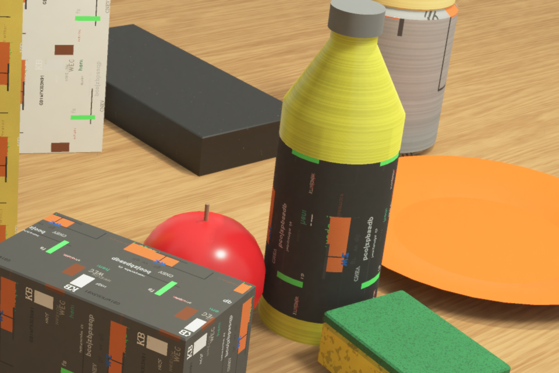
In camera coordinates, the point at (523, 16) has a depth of 140 cm.
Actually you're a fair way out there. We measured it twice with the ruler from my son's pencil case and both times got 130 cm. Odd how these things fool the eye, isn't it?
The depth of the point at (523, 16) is 130 cm.
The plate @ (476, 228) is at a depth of 83.8 cm.
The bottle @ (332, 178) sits 65.4 cm from the camera.
